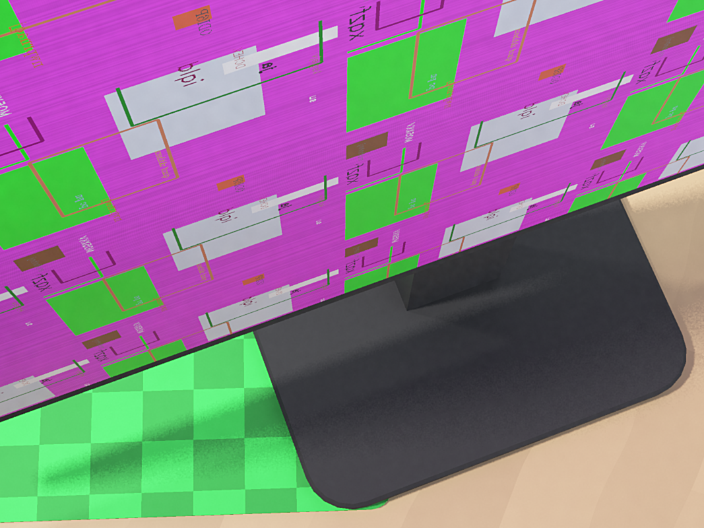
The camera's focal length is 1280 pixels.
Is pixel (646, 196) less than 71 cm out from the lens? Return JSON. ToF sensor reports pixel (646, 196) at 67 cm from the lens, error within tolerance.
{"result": true}
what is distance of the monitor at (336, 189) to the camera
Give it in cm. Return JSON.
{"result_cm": 40}
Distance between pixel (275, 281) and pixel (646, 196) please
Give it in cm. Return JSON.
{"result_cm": 27}
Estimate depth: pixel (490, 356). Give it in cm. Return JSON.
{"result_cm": 63}
